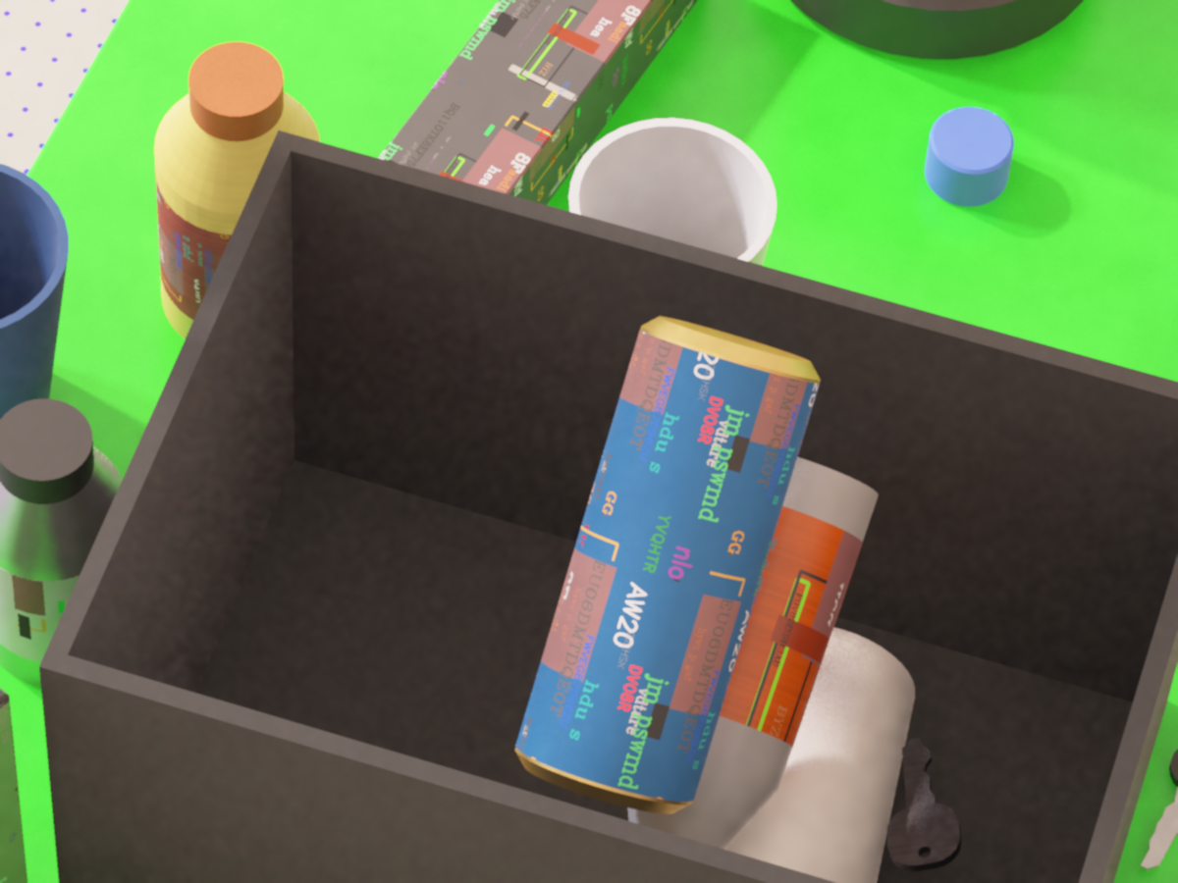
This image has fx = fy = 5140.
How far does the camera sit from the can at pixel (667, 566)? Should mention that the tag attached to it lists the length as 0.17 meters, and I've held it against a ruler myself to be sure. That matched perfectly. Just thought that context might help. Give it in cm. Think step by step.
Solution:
Physical size = 17.0 cm (your figure)
Endpoints: (596, 799), (736, 336)
Size in the image = sqrt((736 - 596)^2 + (799 - 336)^2) = 484 px
Depth = focal length * physical size / size in the image = 5140 * 17.0 / 484 = 180.5 cm
